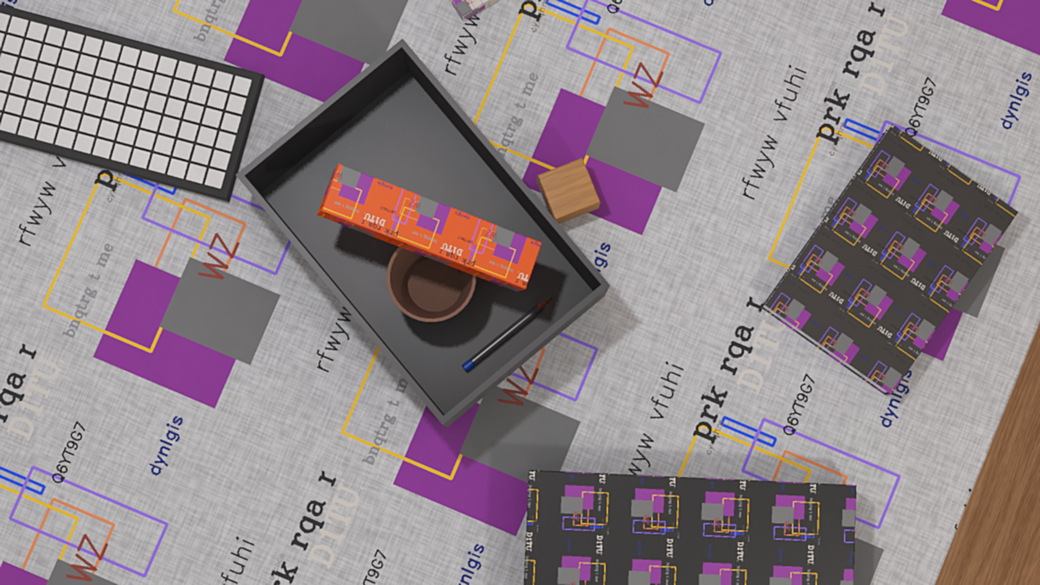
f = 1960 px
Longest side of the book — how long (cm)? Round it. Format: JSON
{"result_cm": 22}
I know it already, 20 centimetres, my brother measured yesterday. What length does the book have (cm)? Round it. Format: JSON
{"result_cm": 20}
